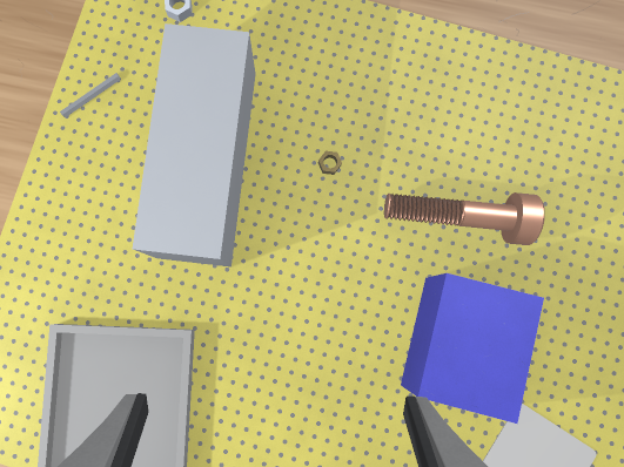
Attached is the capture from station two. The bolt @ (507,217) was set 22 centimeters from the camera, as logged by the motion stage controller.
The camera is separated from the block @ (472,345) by 19.7 centimeters.
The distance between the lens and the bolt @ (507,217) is 22 centimeters.
